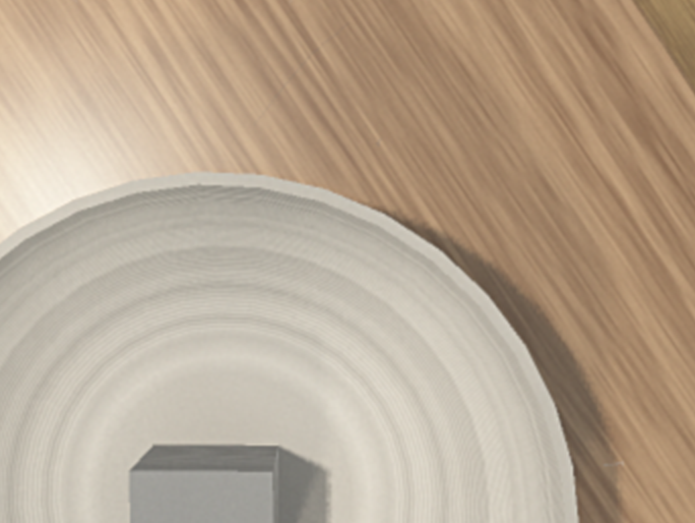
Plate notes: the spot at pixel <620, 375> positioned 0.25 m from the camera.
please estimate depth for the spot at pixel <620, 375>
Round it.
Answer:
0.25 m.
